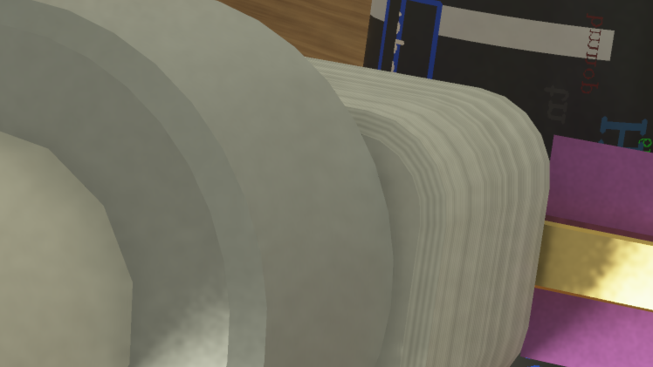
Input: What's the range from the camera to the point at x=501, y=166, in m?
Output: 0.295
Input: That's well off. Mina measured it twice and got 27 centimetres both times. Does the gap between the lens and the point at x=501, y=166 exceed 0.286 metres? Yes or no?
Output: no
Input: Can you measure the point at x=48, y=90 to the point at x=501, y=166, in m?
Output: 0.071
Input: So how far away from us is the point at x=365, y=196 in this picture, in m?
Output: 0.242
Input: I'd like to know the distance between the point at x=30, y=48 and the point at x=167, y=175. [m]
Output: 0.019
